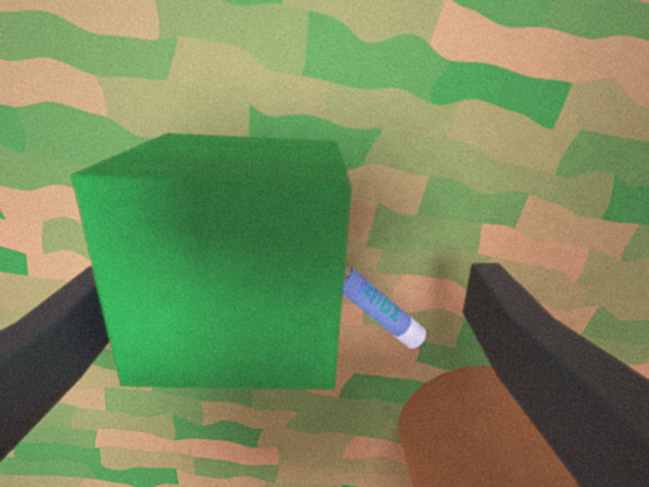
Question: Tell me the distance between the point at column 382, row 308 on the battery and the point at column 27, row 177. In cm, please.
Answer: Approximately 14cm

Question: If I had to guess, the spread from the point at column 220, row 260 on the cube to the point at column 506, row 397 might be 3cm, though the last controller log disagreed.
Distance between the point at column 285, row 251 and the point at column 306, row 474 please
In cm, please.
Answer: Approximately 17cm

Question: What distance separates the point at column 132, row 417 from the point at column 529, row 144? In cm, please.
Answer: Approximately 21cm

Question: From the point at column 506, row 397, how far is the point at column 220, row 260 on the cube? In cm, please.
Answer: Approximately 14cm

